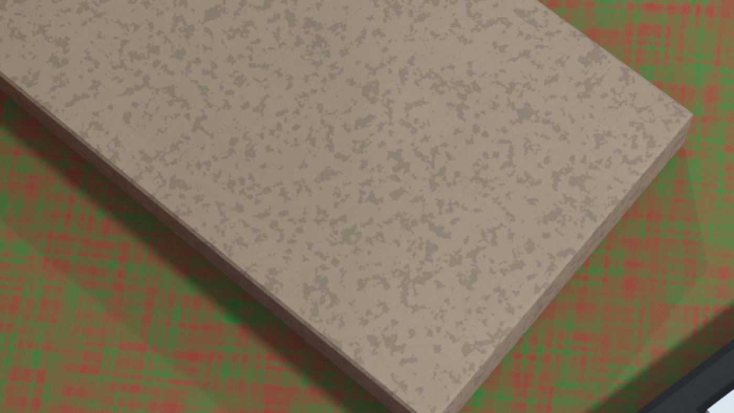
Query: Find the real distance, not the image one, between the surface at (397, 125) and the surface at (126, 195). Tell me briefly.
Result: ~2.8 in
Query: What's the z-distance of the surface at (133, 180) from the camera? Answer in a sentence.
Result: It's about 16.3 in away.
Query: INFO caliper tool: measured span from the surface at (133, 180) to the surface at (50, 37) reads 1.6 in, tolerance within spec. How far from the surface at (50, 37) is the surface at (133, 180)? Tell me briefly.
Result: Using the given value, 1.6 in.
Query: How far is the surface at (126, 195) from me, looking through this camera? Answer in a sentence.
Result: The camera is 16.2 in from the surface at (126, 195).
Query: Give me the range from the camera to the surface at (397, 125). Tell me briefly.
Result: Depth: 15.4 in.
